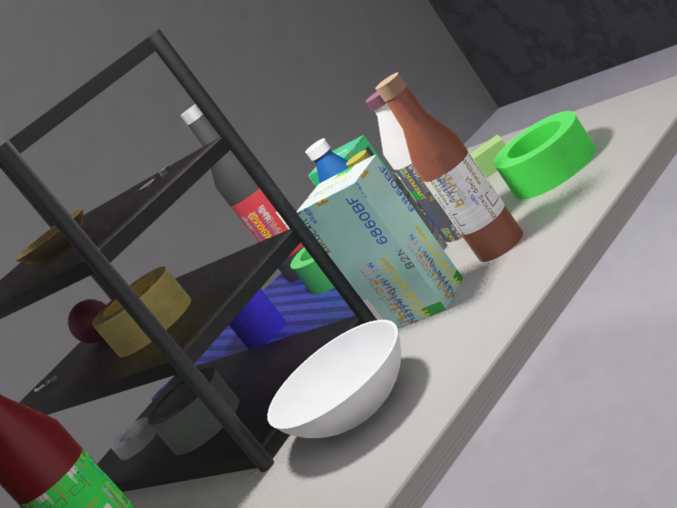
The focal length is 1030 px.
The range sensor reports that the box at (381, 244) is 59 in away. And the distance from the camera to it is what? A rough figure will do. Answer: It's 59 in away.
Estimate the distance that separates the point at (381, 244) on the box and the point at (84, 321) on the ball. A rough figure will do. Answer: Straight line: 23 in.
